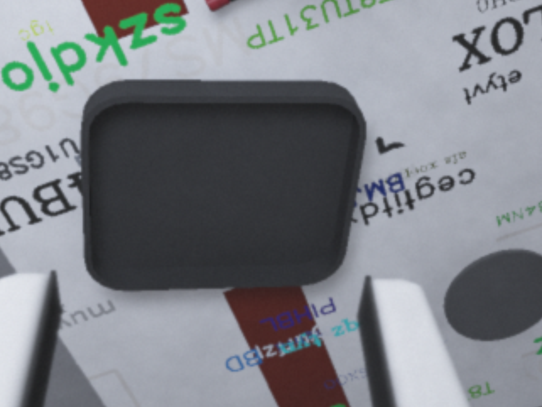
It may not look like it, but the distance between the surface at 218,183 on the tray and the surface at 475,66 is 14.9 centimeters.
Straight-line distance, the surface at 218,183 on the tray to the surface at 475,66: 14.9 centimeters.
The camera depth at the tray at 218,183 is 42.5 centimeters.
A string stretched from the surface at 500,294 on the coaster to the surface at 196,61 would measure 25.3 centimeters.
